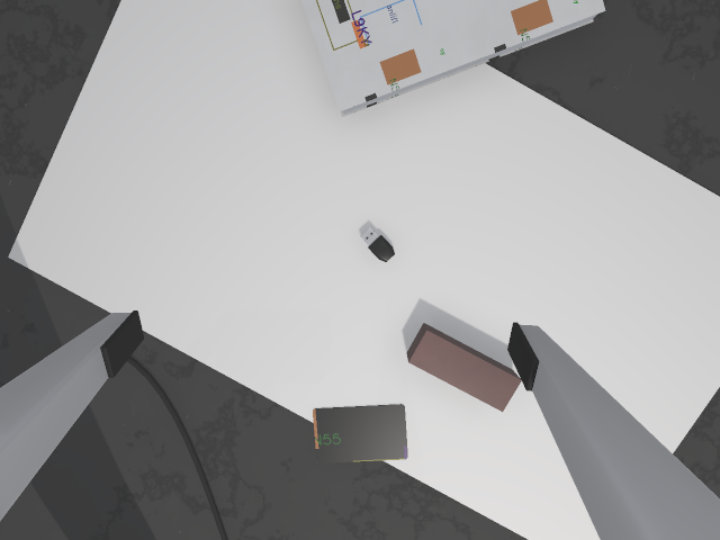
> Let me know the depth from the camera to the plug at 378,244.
roughly 389 millimetres
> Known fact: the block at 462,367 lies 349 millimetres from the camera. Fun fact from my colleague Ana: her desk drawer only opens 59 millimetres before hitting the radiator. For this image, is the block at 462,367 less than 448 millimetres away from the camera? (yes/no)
yes
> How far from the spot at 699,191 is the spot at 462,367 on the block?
roughly 230 millimetres
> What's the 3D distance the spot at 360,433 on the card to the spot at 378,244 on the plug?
roughly 164 millimetres
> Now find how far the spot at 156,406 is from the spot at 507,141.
roughly 370 millimetres
